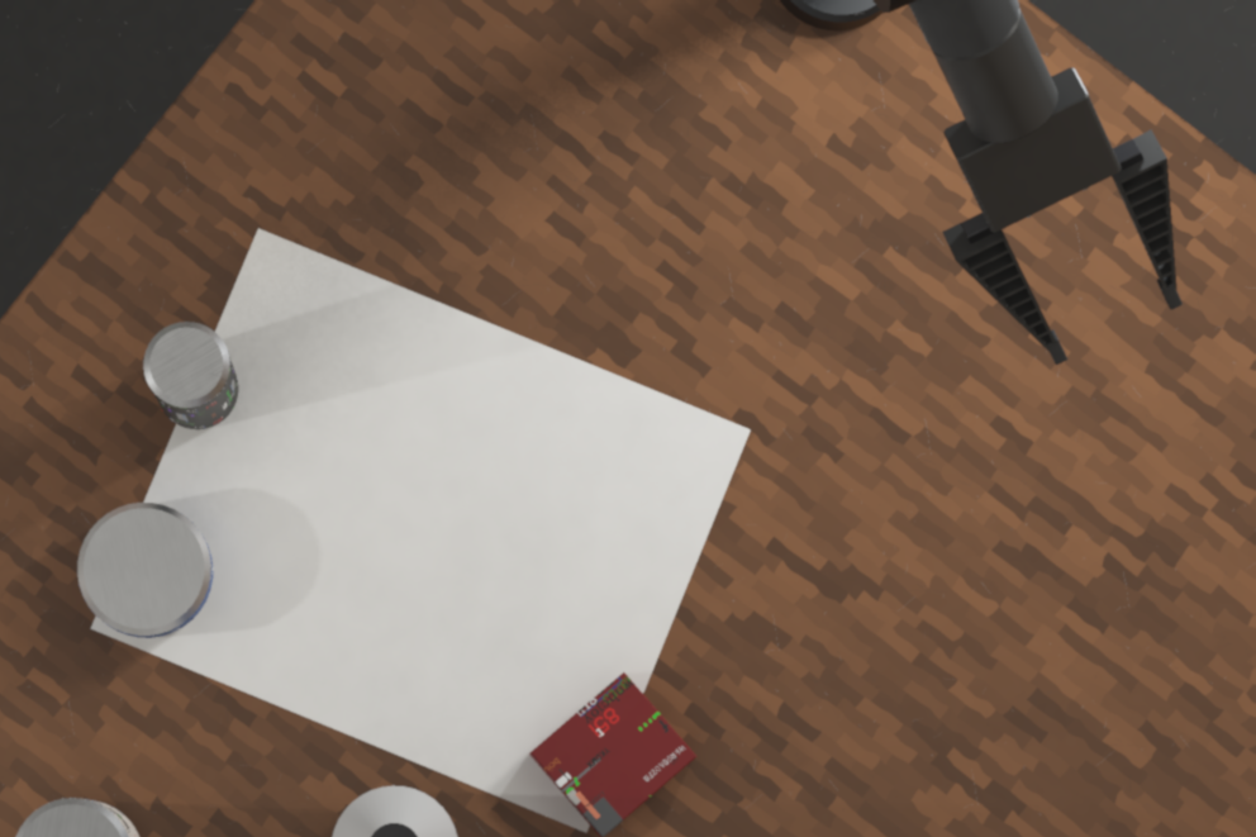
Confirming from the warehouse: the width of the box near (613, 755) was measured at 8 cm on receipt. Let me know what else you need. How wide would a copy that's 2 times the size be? 16 cm
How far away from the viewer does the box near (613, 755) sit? 254 cm
